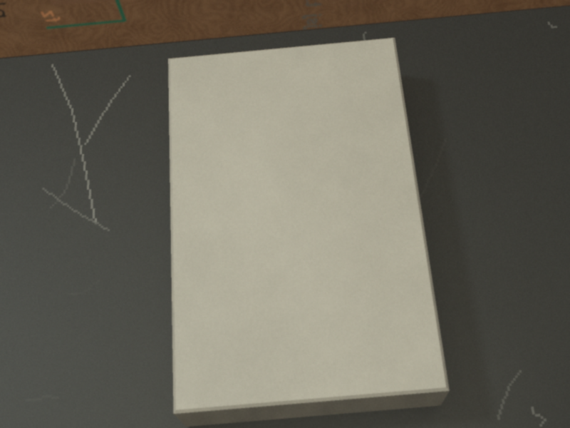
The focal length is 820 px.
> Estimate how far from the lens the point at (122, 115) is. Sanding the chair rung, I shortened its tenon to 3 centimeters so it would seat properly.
28.2 centimeters
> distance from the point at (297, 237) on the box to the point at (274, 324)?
2.7 centimeters
